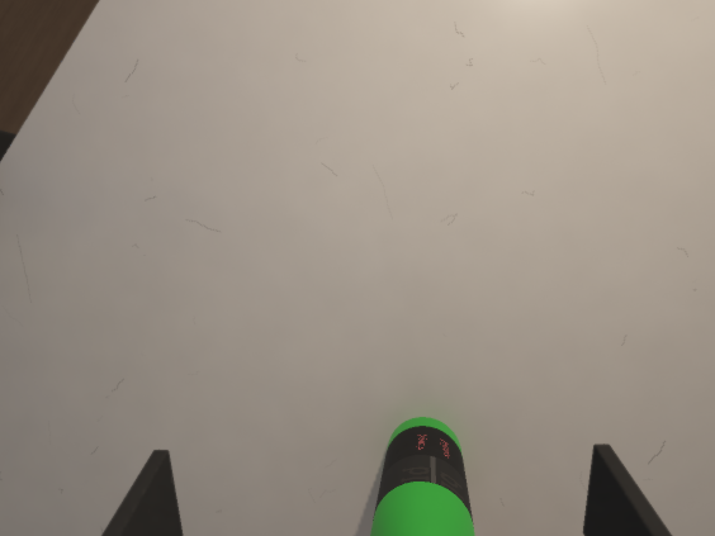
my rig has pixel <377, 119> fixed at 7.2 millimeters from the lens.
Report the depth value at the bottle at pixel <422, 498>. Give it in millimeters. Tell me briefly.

Close to 210 millimeters.

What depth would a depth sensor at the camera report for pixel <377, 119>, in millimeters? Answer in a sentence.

7.2 millimeters can't be right. It looks like about 300 millimeters.

